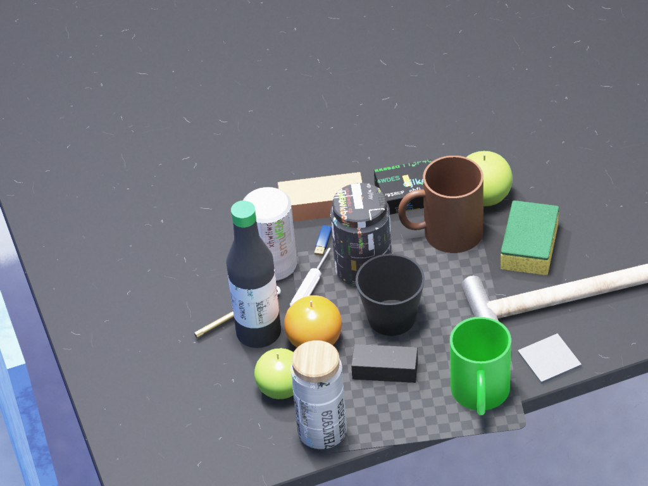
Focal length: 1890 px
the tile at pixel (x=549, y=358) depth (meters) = 2.44
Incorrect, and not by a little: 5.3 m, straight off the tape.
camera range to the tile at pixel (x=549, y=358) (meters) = 5.3
